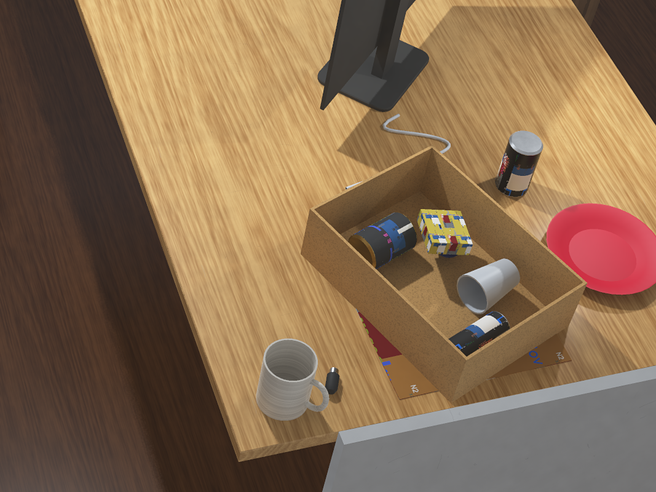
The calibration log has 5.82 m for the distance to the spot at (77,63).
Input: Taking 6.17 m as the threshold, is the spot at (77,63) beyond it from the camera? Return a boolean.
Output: false
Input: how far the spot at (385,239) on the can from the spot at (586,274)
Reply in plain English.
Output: The spot at (385,239) on the can and the spot at (586,274) are 0.56 m apart.
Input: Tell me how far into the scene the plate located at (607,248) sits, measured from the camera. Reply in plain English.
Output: The camera is separated from the plate located at (607,248) by 3.87 m.
